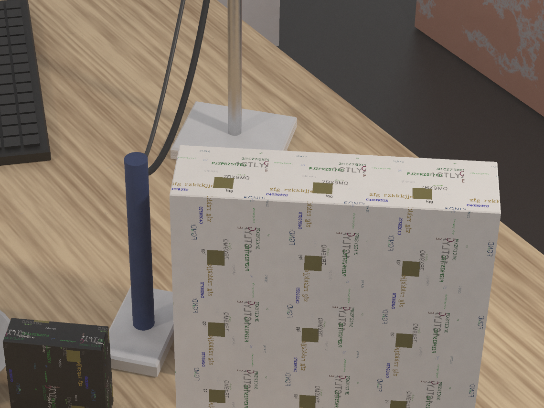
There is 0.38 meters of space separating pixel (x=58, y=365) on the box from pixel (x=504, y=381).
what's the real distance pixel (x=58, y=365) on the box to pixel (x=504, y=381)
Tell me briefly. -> 0.38 meters
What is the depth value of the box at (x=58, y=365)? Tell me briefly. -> Depth: 1.257 meters.
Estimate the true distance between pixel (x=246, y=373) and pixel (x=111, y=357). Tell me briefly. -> Straight line: 0.237 meters.
